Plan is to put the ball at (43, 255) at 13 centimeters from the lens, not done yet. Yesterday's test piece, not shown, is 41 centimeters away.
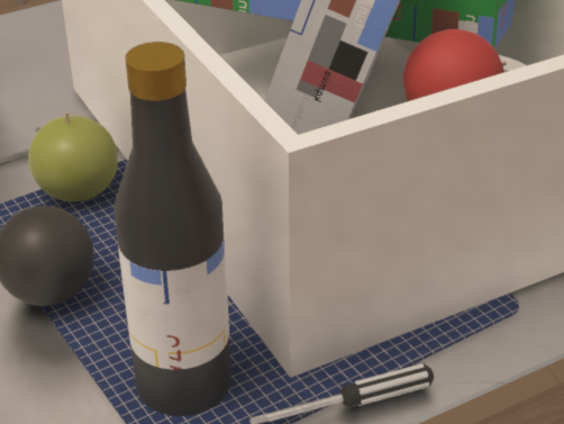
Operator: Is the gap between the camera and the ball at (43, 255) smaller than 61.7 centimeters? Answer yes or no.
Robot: No.
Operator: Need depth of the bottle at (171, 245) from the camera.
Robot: Estimated at 61.5 centimeters.
